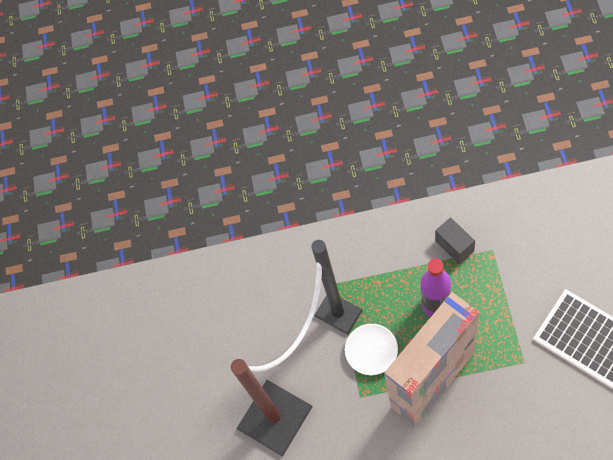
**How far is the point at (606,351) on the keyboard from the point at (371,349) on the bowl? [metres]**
roughly 0.48 m

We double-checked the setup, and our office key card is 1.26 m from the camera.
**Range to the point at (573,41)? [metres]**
About 3.24 m.

